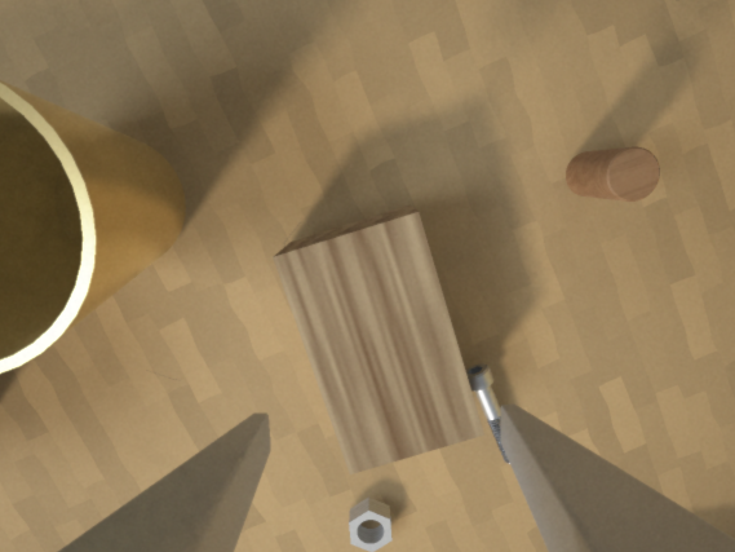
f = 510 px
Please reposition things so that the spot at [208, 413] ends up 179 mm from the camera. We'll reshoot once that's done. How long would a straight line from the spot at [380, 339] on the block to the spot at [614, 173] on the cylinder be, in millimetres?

102

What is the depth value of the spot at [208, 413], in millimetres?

239

